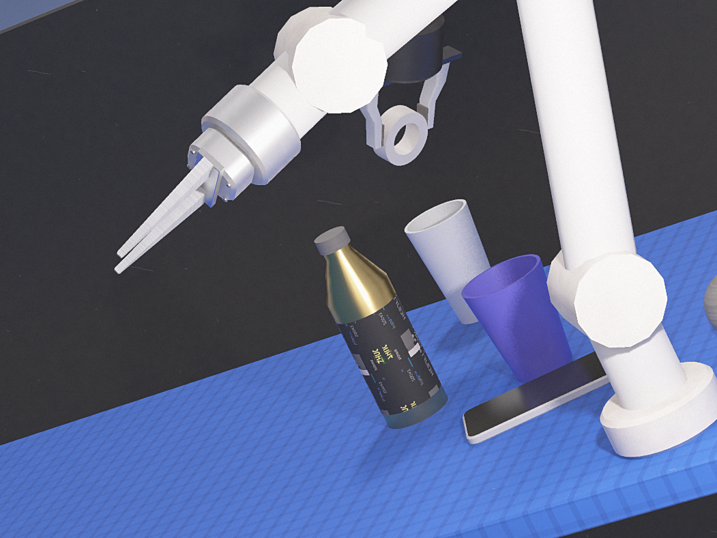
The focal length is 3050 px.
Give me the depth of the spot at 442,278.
2.95 meters
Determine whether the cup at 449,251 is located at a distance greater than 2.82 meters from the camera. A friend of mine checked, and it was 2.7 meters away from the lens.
no
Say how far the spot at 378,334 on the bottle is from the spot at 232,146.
0.39 meters
